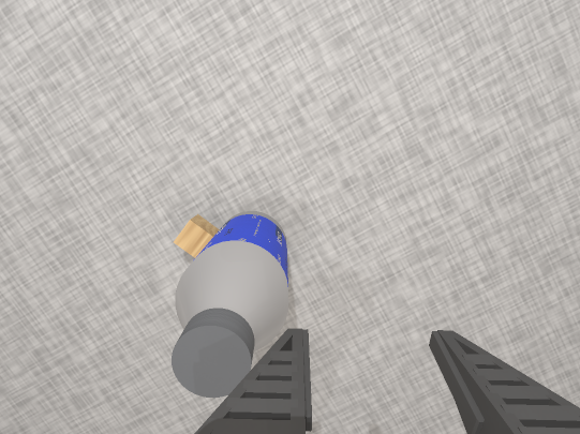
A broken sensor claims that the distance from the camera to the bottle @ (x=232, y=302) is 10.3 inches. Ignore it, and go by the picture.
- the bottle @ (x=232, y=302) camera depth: 5.2 inches
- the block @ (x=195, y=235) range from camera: 9.4 inches
